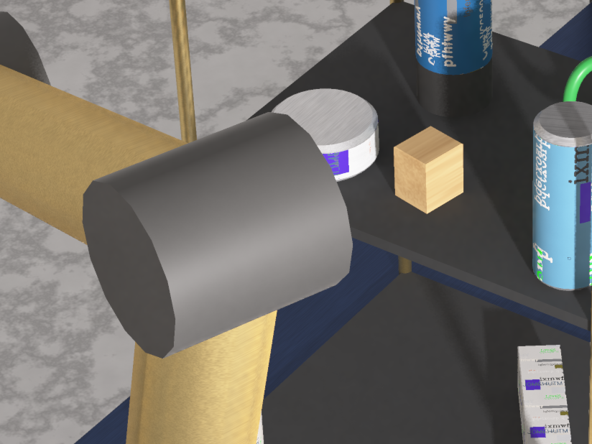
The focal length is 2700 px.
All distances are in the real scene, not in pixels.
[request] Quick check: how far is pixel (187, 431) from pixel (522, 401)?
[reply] 0.62 m
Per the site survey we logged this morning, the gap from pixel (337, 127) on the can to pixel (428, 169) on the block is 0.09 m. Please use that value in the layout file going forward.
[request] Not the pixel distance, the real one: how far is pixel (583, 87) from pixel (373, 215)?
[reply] 0.22 m
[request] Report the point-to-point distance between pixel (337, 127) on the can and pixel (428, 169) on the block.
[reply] 0.09 m
